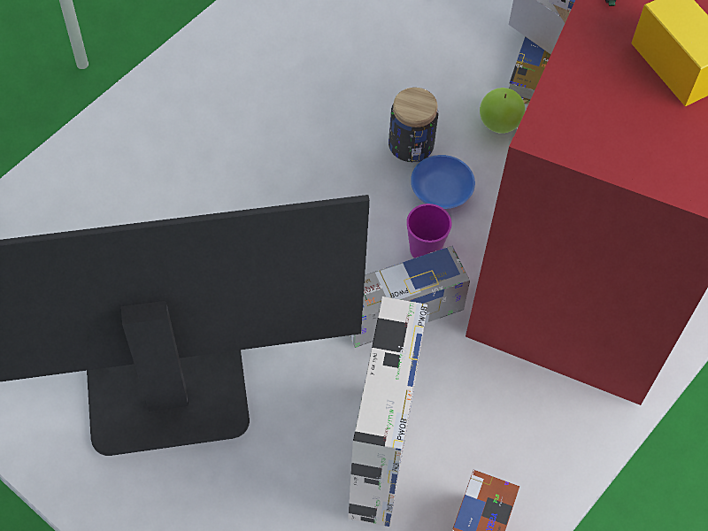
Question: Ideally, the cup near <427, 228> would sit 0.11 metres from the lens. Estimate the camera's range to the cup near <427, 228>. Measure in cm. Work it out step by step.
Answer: Actual span ≈ 6.7 cm
Edges: (408, 232), (450, 226)
Span in the image = √((450 - 408)² + (232 - 226)²) = 42 px
Focal length ≈ 1250 px
Distance = focal length × actual span / span in the image = 1250 × 6.7 / 42 = 199.4 cm
